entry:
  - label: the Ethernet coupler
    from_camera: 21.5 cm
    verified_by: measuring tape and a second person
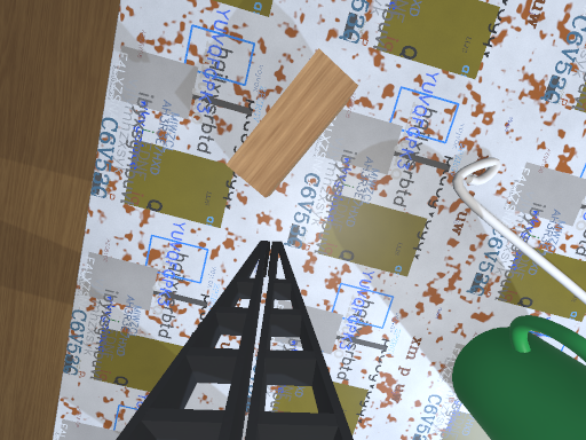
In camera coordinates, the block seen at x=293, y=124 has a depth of 14.5 cm.
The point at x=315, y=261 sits 19.3 cm from the camera.
